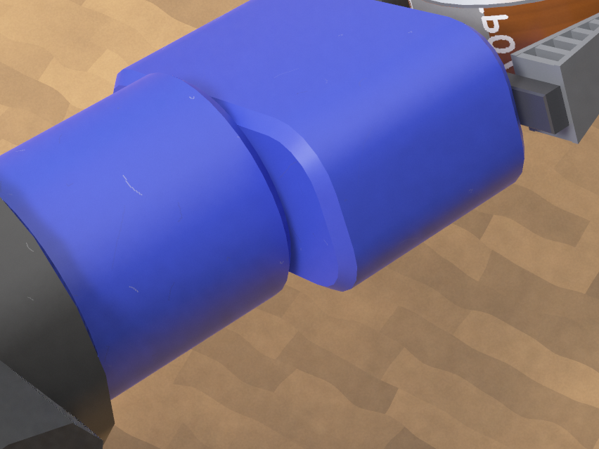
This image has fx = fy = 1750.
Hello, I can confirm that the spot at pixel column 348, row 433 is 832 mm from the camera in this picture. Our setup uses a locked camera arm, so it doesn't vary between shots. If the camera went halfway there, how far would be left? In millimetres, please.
416 millimetres.
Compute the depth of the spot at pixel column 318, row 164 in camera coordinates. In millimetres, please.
About 568 millimetres.
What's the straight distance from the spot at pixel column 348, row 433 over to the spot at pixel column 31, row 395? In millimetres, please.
About 331 millimetres.
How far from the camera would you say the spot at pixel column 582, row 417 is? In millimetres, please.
About 834 millimetres.
